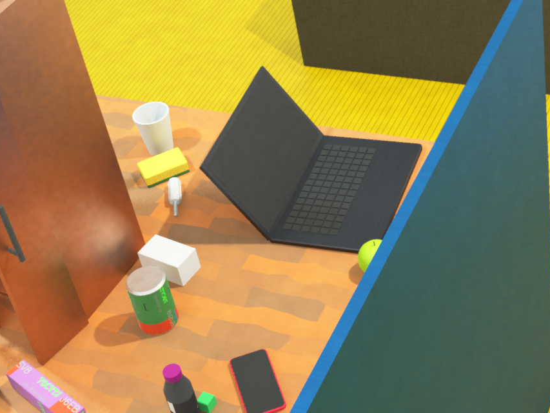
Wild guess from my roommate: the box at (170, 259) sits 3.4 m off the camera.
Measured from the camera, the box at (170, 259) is 2.29 m away.
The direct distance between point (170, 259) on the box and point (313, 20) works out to 1.78 m.
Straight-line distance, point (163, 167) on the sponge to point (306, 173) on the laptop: 0.31 m.
